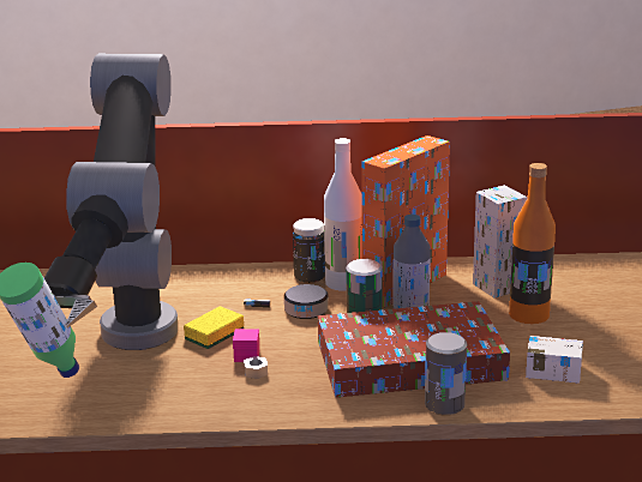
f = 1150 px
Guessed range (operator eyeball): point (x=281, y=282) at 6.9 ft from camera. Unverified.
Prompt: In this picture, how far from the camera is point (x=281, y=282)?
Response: 7.6 ft

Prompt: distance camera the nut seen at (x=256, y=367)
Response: 6.5 ft

